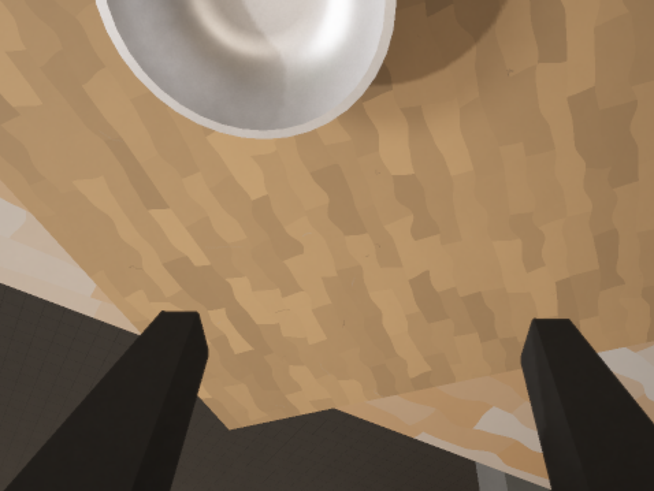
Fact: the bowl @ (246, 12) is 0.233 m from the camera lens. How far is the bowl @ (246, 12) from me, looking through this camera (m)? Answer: 0.233 m
